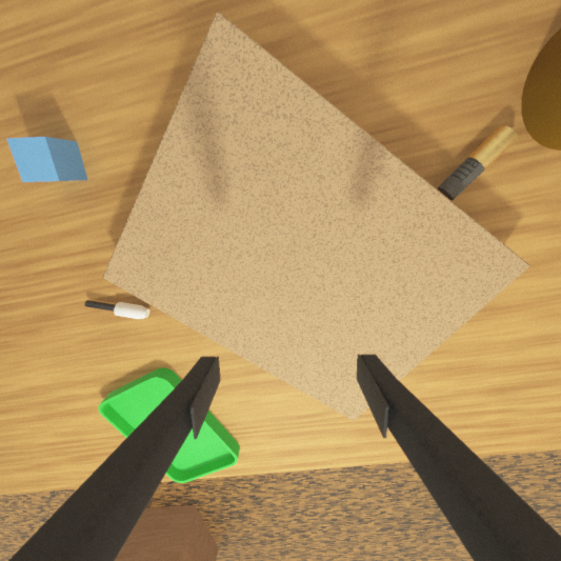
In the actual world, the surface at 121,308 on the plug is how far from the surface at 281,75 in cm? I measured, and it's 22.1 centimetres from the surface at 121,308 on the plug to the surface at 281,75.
22.1
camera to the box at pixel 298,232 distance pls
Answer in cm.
18.1
